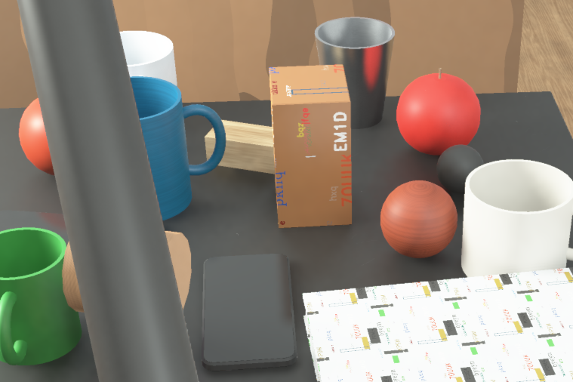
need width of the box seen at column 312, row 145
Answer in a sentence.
The width of the box seen at column 312, row 145 is 2.6 in.
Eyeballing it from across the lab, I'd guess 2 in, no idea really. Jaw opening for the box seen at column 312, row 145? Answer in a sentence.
The box seen at column 312, row 145 has a width of 2.6 in.
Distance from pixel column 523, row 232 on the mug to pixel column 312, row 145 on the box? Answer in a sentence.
From pixel column 312, row 145 on the box to pixel column 523, row 232 on the mug it is 8.1 in.
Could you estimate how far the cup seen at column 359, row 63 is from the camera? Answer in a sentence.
The distance between the lens and the cup seen at column 359, row 63 is 45.8 in.
